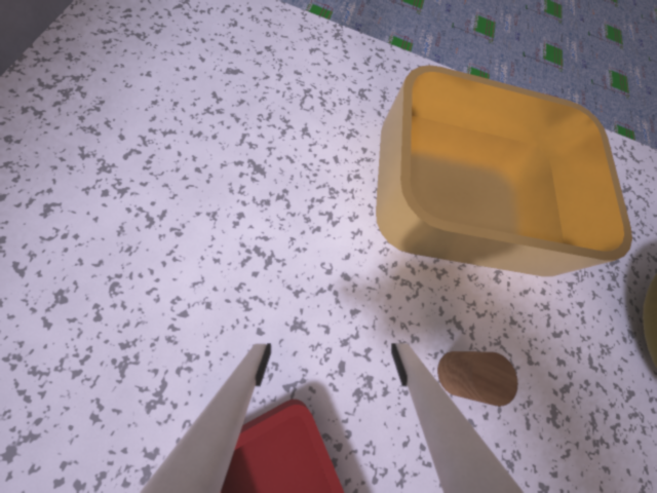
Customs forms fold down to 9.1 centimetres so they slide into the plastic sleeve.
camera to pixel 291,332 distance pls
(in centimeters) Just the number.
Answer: 20.1
